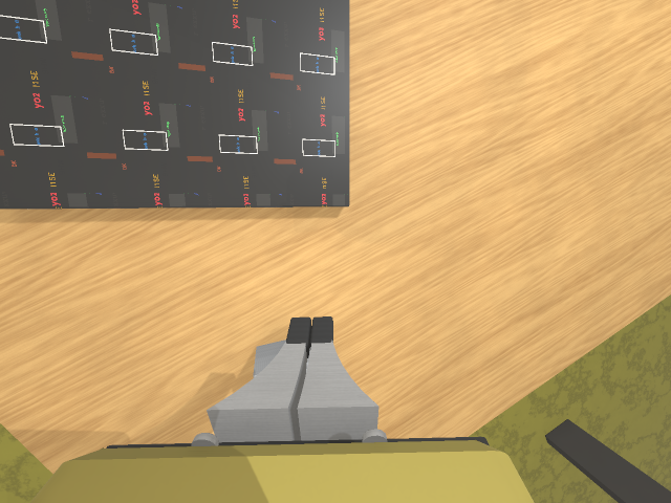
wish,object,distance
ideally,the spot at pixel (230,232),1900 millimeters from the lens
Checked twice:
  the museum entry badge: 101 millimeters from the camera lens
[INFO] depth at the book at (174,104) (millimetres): 159
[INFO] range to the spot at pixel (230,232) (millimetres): 192
